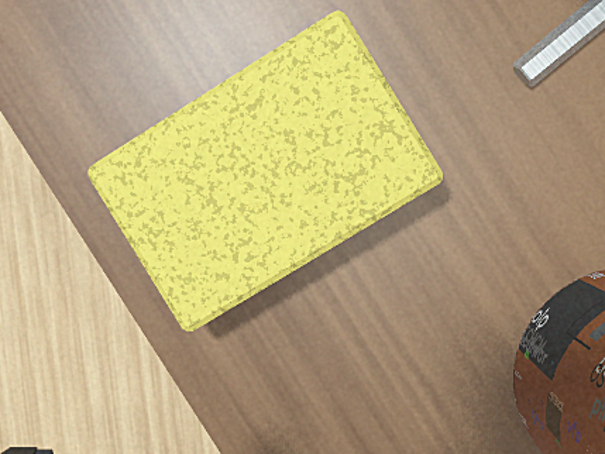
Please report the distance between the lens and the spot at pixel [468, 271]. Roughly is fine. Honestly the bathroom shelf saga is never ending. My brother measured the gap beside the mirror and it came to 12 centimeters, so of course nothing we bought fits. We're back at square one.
Around 25 centimeters.

